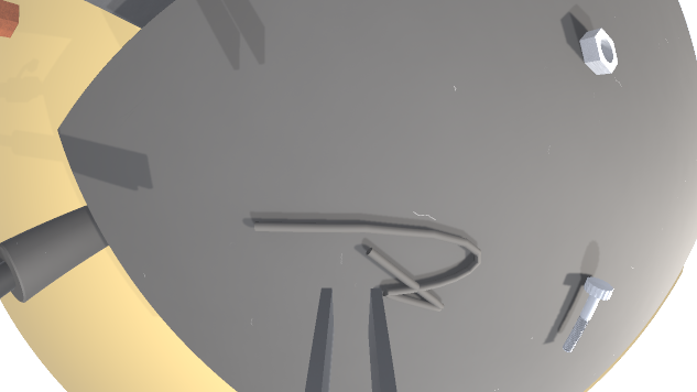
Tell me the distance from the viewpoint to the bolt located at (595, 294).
18.8 centimetres
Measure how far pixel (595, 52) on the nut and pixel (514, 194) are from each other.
16.1 centimetres
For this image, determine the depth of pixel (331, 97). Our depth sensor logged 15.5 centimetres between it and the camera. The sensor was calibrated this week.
15.5 centimetres
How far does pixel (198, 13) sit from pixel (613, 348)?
77.9 centimetres
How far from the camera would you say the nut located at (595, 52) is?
14.2 centimetres
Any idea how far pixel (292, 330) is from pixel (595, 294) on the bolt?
30.9 centimetres
